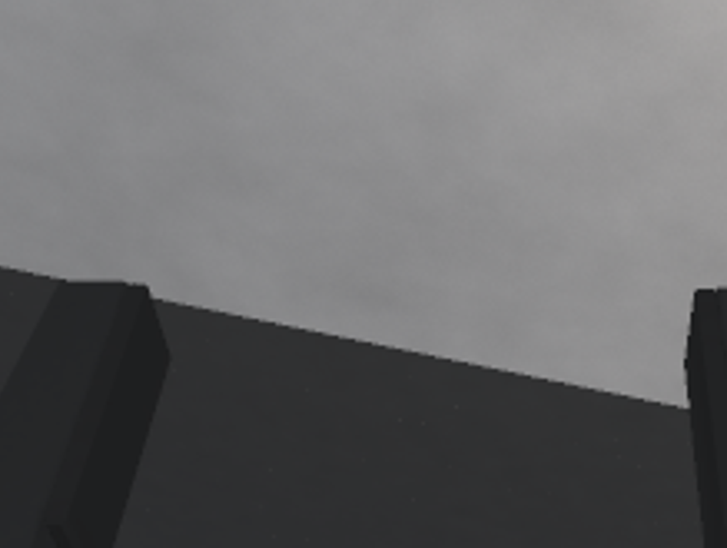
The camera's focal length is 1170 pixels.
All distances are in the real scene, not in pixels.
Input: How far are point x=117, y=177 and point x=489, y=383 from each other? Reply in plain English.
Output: The 3D distance between point x=117, y=177 and point x=489, y=383 comes to 1.296 meters.
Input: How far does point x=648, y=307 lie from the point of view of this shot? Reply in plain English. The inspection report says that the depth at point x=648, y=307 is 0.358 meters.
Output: The z-distance from the camera to point x=648, y=307 is 0.358 meters.
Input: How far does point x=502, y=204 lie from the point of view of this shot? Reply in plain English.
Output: The camera is separated from point x=502, y=204 by 0.34 meters.
